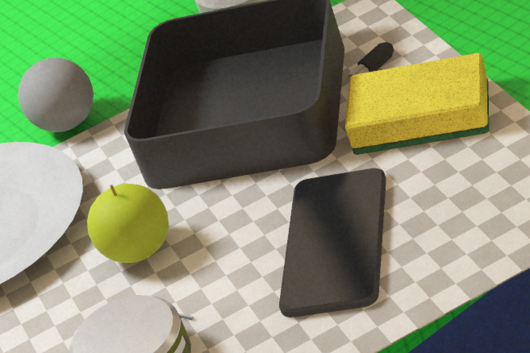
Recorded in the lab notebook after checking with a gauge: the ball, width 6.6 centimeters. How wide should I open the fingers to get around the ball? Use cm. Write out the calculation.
True span ≈ 6.6 cm, as given
Answer: 6.6 cm
